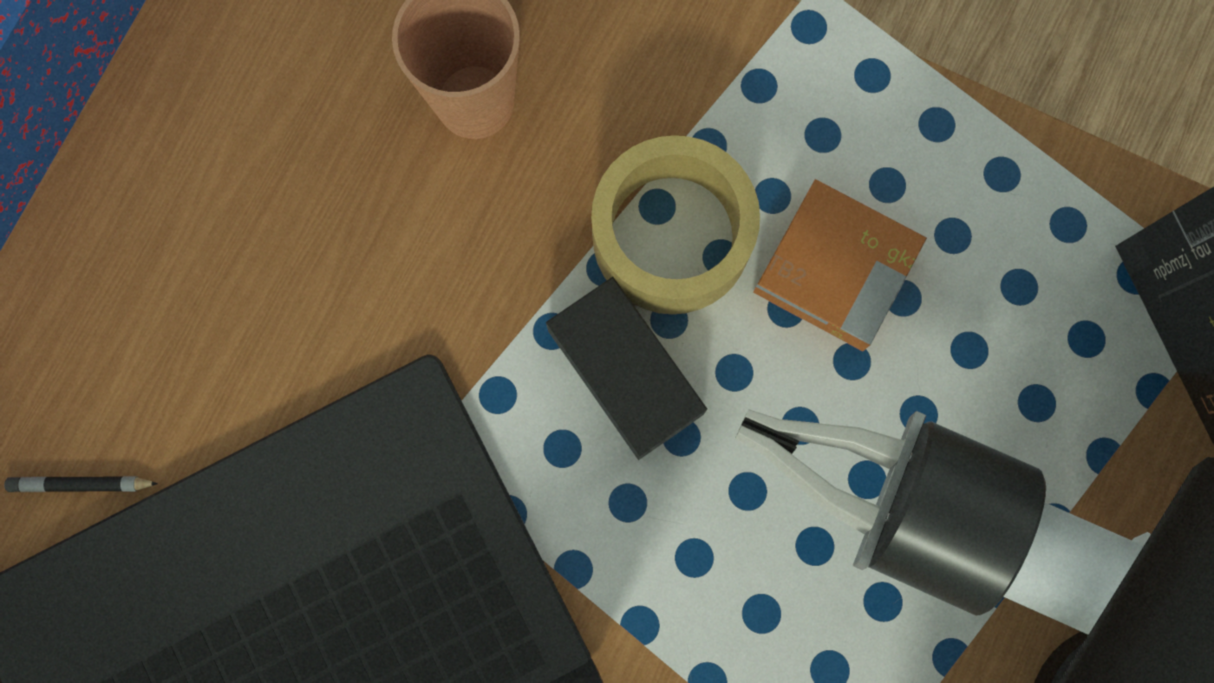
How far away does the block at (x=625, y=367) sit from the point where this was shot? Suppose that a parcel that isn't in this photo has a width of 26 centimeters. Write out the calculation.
Physical span ≈ 5.0 cm
Edge pixels: (590, 392), (660, 343)
Apparent span = √((660 − 590)² + (392 − 343)²) = 85 px
Focal length ≈ 1270 px
Distance = focal length × physical span ÷ apparent span = 1270 × 5.0 ÷ 85 = 74.7 cm
